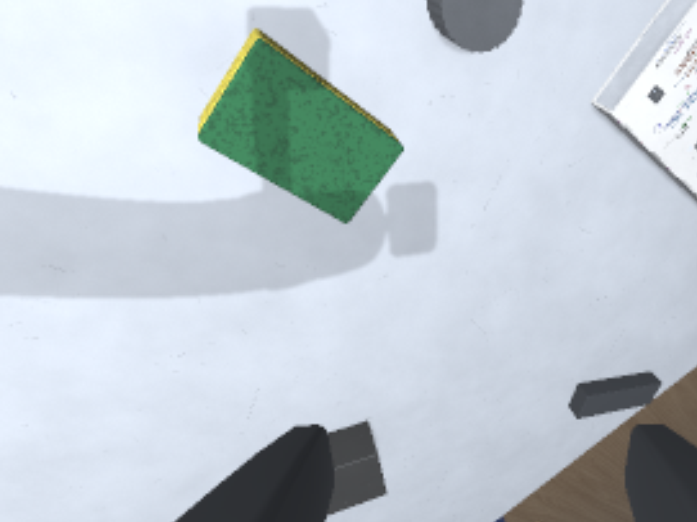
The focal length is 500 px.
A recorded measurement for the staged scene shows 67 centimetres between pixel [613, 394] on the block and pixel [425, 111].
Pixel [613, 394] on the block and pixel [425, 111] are 67 centimetres apart.
